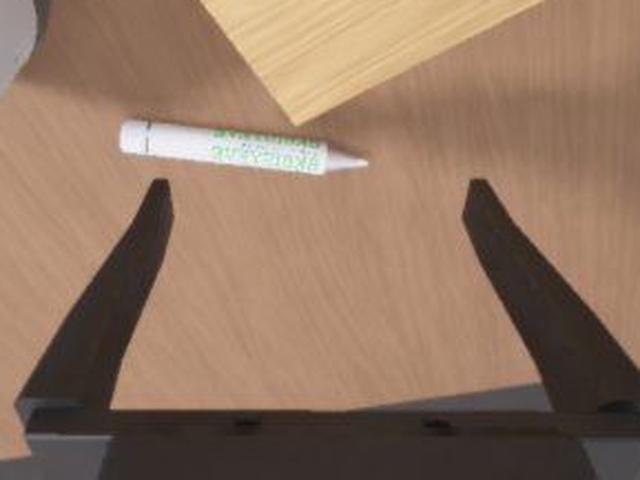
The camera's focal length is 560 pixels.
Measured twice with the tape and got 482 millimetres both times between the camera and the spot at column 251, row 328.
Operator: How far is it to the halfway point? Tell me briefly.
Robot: That comes to 241 millimetres.
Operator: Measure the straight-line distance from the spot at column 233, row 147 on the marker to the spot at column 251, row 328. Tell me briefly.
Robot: It comes to 204 millimetres.
